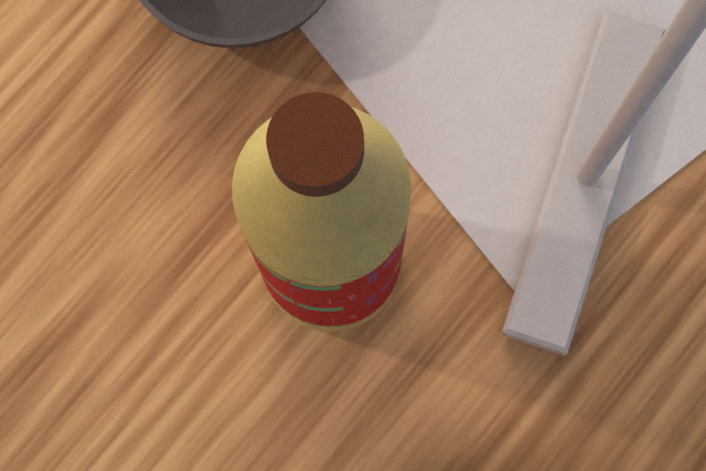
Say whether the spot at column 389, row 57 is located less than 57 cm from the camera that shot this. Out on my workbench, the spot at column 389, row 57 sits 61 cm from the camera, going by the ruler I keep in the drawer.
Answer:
no
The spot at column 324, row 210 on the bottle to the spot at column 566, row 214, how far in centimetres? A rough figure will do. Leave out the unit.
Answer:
19
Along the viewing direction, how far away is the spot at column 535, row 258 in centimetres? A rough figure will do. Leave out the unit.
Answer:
58
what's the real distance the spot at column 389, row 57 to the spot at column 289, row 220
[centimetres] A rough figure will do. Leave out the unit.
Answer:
20
